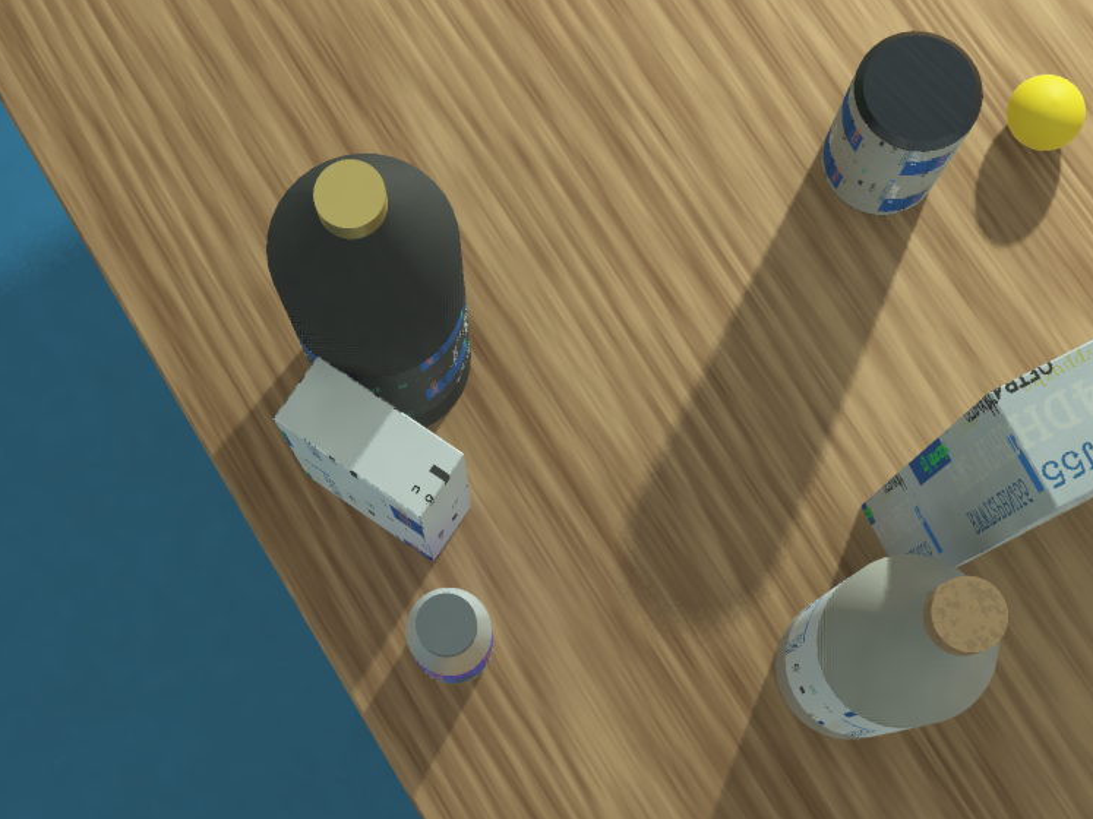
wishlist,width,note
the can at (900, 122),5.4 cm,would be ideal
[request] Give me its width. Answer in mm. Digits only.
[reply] 63
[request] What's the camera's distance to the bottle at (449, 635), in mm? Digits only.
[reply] 970
